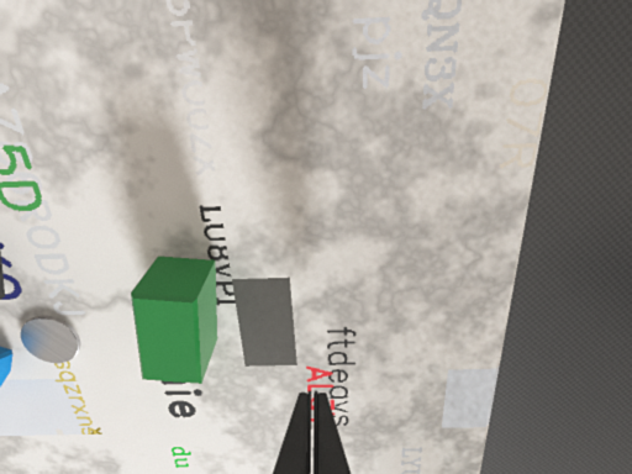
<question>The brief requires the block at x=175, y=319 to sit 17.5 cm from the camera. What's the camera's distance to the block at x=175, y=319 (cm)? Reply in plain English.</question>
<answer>The camera is separated from the block at x=175, y=319 by 12.9 cm.</answer>
